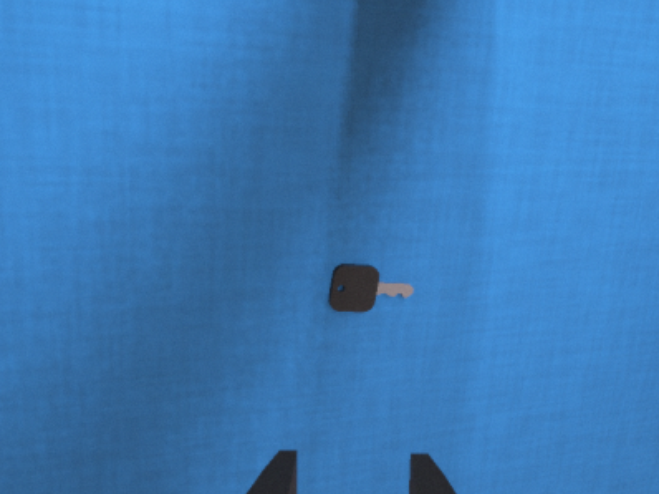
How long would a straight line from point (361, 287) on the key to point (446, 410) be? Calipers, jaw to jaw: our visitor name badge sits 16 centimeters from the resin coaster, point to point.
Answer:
roughly 10.5 centimeters
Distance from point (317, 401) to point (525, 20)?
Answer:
About 23.4 centimeters, straight-line.
